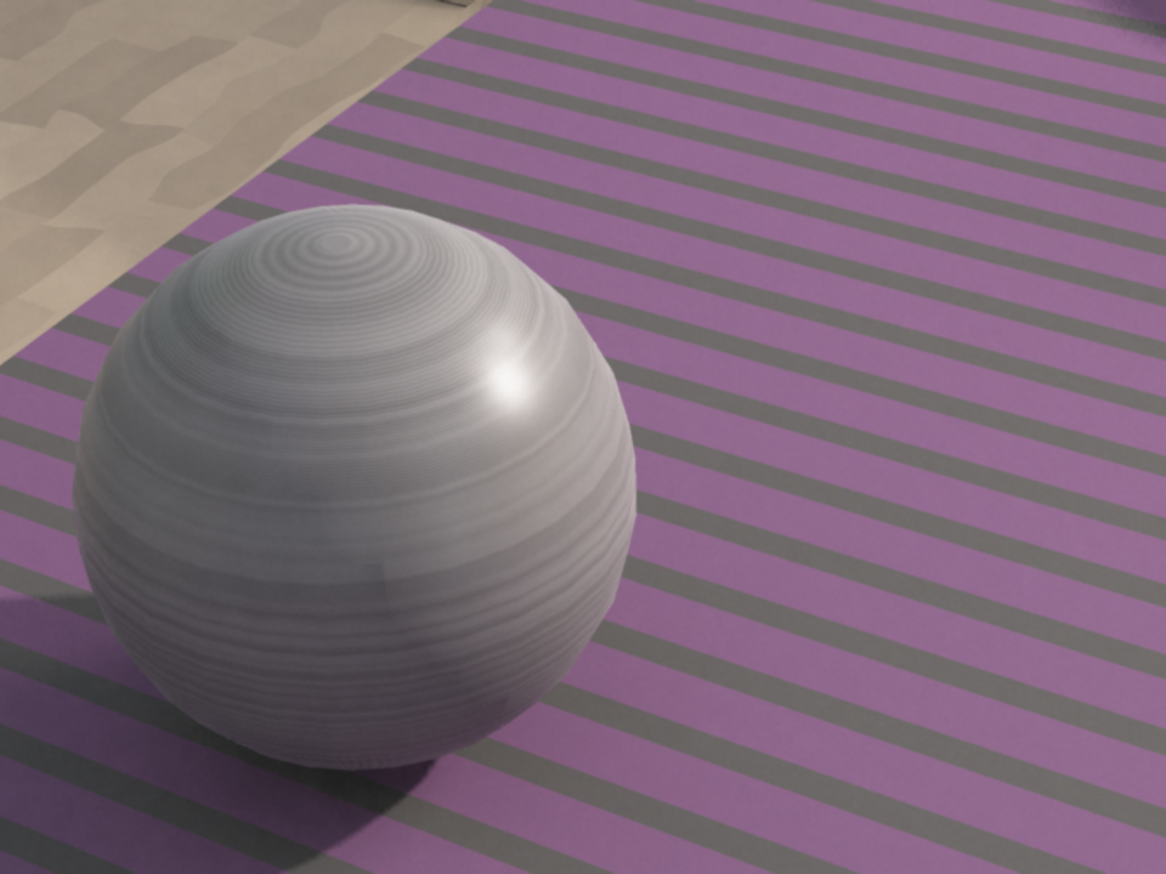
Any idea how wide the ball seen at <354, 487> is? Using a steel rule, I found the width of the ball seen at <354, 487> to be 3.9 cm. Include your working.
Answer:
True size = 3.9 cm (your figure)
No estimate is needed, so the answer is 3.9 cm.
